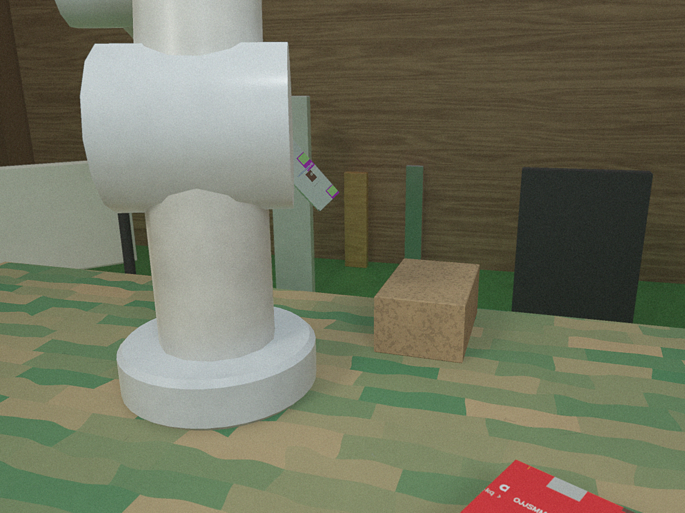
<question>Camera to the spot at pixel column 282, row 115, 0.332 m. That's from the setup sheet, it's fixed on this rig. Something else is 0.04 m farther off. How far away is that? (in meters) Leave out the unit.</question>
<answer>0.372</answer>
